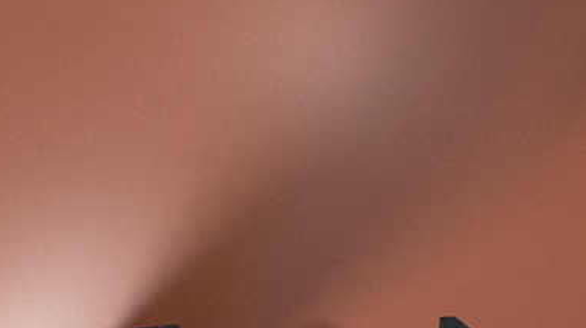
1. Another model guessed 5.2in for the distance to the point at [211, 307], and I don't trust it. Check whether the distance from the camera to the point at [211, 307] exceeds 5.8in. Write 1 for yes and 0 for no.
1
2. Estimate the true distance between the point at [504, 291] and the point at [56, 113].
7.3in
